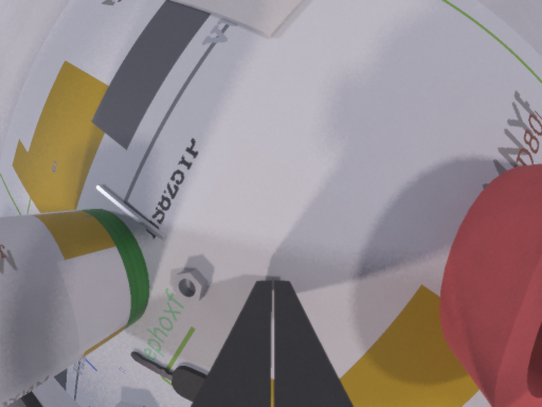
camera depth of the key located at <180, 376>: 4.2 in
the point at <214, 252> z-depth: 4.1 in
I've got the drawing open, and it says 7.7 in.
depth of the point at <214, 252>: 7.7 in
